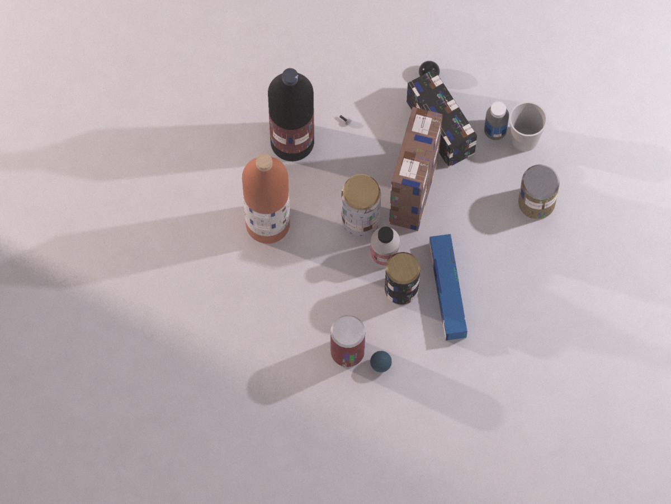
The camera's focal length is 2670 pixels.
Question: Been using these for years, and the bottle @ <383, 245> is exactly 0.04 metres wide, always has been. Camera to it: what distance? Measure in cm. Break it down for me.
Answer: Physical size = 4.0 cm, as given
Edges: (371, 247), (398, 247)
Apparent size = 398 - 371 = 27 px
Distance from the camera = focal length * physical size / apparent size = 2670 * 4.0 / 27 = 395.6 cm
